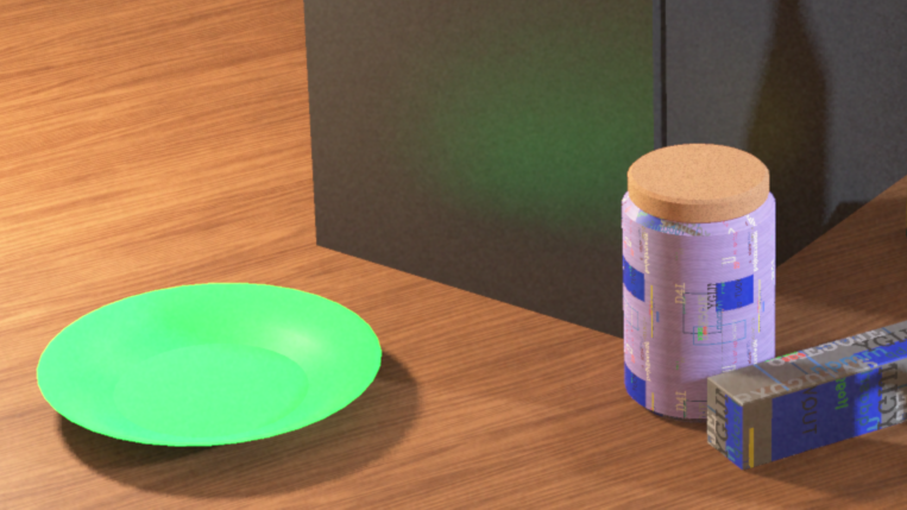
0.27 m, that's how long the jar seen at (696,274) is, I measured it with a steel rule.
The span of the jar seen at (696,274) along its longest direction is 0.27 m.
